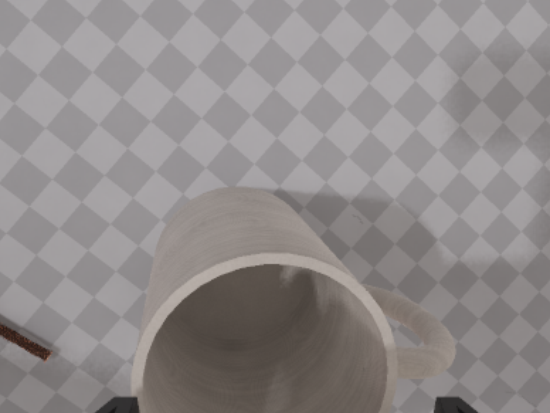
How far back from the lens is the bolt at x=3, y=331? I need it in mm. 252 millimeters
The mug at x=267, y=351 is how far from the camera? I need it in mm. 253 millimeters
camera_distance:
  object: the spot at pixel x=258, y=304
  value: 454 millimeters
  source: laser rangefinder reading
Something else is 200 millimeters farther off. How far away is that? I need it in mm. 654 millimeters
